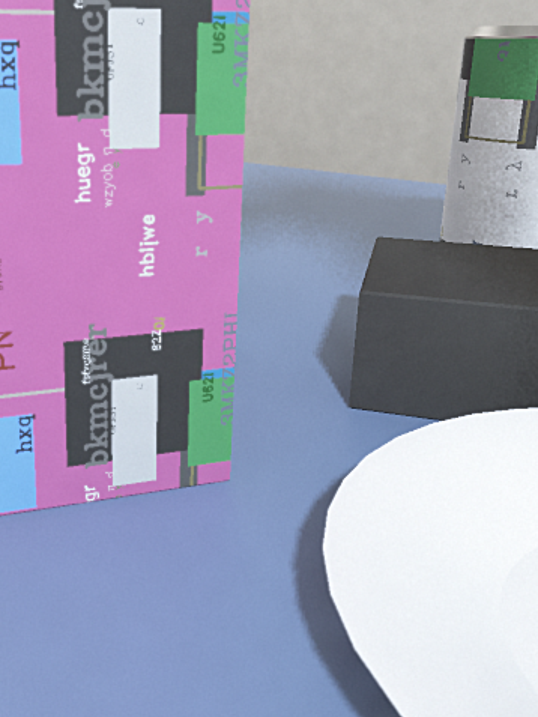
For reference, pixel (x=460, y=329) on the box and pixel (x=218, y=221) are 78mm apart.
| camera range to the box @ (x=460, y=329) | 209mm. |
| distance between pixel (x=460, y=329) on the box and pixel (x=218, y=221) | 78mm. |
